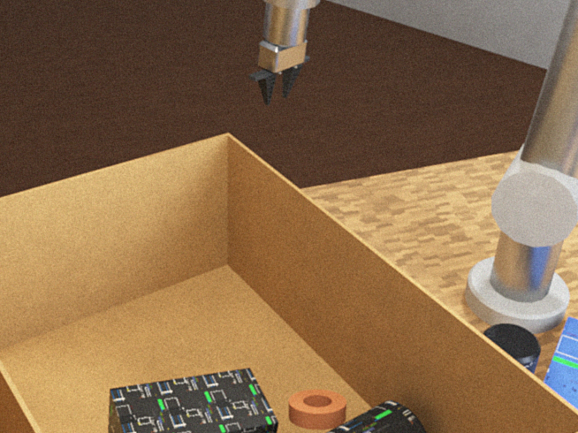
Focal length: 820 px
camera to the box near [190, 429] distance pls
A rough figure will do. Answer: ~0.83 m
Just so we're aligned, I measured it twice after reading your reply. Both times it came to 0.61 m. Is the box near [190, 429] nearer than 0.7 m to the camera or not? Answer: yes
